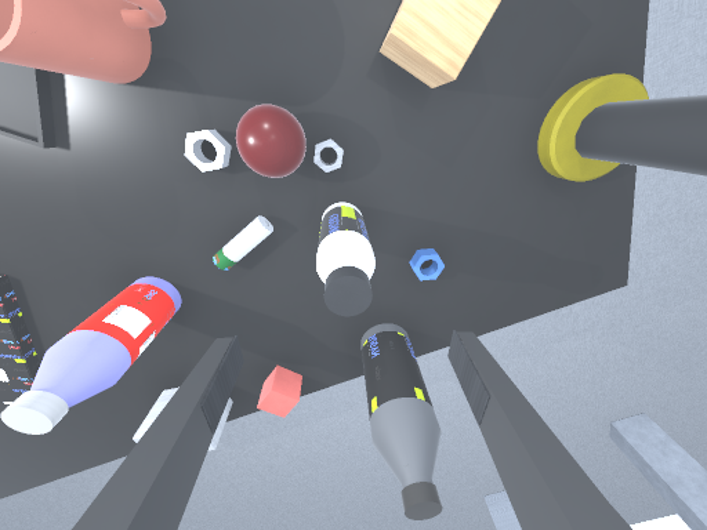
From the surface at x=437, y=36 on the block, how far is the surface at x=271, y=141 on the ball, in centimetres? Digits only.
13.5
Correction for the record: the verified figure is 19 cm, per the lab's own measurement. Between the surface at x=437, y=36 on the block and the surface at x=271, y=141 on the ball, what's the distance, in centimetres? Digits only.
19
